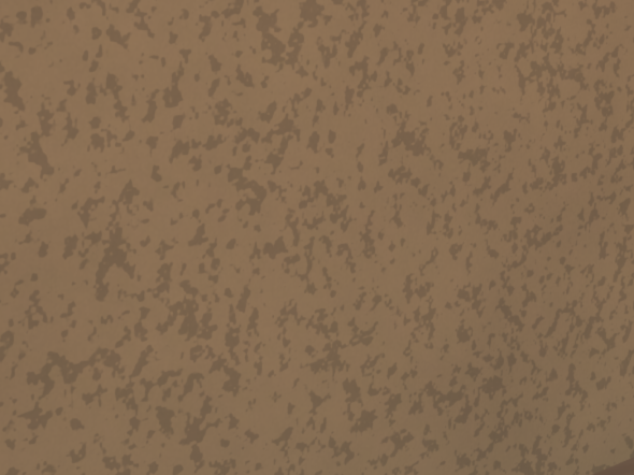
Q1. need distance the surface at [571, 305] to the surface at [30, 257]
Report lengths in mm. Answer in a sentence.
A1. Measured in 3D, the distance from the surface at [571, 305] to the surface at [30, 257] is 144 mm.

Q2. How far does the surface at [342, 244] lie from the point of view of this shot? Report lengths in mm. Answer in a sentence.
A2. Measured from the camera, the surface at [342, 244] is 314 mm away.

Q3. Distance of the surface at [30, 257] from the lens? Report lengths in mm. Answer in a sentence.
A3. Seen from the camera, the surface at [30, 257] lies at a depth of 265 mm.

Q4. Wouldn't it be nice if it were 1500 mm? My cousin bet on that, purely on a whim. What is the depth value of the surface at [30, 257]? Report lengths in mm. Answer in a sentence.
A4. The depth of the surface at [30, 257] is 265 mm.

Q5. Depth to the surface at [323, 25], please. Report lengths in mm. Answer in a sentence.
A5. The distance between the lens and the surface at [323, 25] is 298 mm.

